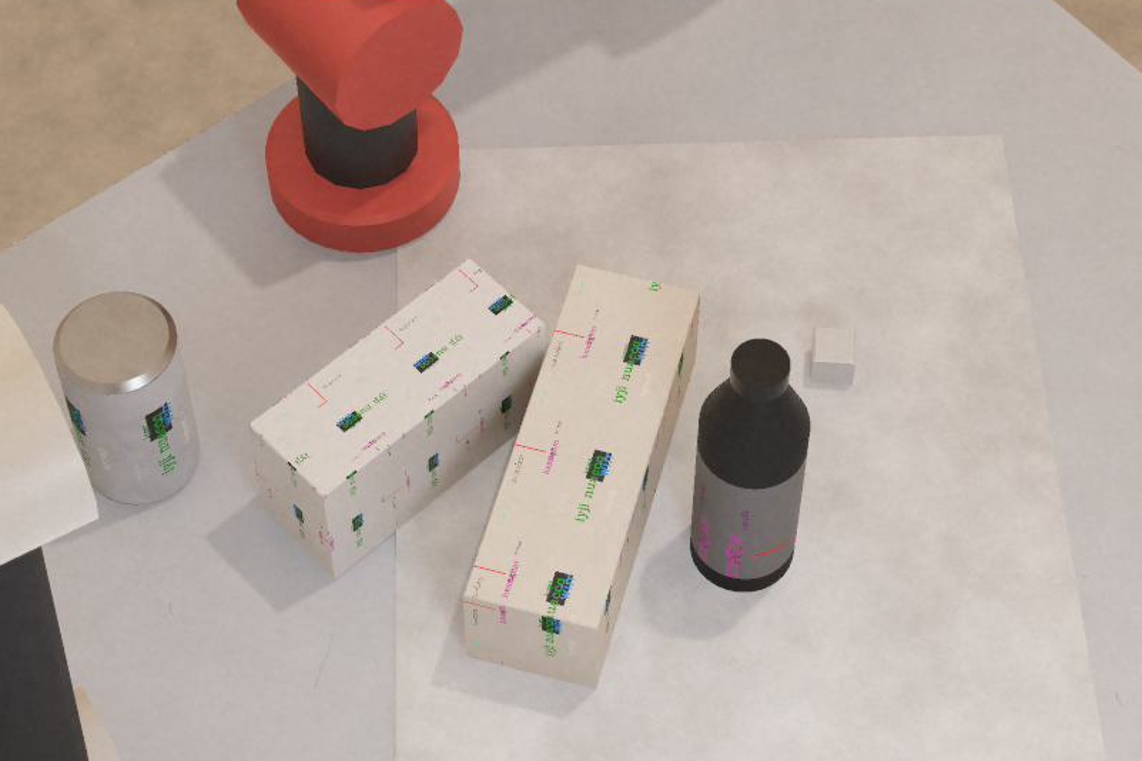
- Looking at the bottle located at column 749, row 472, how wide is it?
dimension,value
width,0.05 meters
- 0.05 meters.
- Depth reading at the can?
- Around 1.28 meters.
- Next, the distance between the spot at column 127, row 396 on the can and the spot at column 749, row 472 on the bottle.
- Around 0.3 meters.
